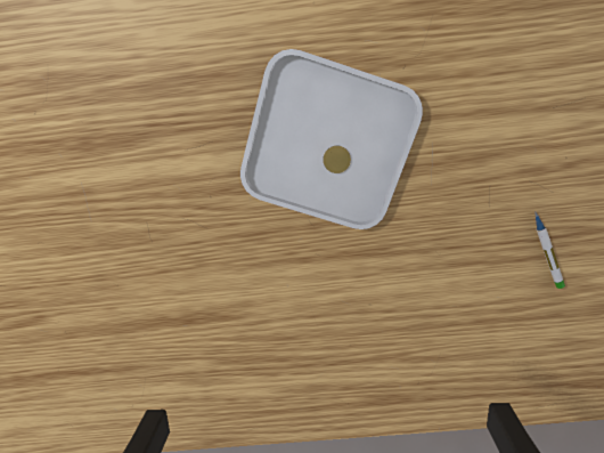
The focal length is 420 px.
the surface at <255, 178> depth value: 0.38 meters
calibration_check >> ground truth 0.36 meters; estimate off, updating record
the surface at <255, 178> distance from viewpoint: 0.36 meters
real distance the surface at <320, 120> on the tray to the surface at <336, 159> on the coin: 0.03 meters
